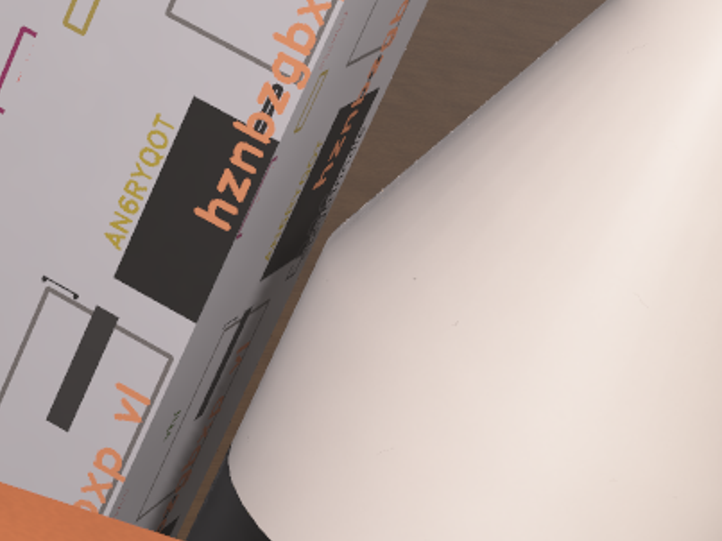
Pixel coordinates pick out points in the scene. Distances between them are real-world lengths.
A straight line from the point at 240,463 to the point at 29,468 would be 42 millimeters long.
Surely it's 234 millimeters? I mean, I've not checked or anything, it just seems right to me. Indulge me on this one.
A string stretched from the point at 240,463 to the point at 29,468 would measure 42 millimeters.
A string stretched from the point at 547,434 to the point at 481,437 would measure 9 millimeters.
